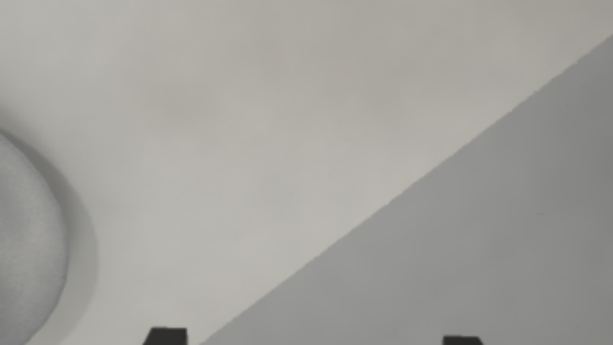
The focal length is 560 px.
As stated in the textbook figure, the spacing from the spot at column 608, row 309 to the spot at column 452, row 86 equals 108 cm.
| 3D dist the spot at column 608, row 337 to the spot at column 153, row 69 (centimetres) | 122 |
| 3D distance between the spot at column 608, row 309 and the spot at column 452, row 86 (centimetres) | 108 |
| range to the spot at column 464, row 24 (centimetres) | 20 |
